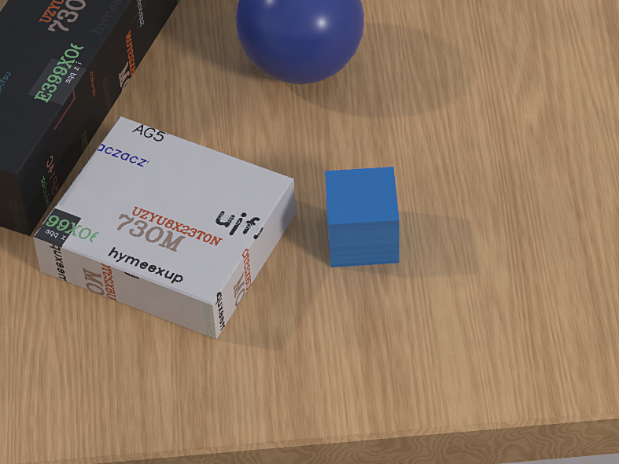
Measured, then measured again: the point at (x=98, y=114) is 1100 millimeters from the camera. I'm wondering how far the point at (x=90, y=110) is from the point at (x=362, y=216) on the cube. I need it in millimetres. 158
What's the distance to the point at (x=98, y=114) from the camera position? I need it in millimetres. 1100
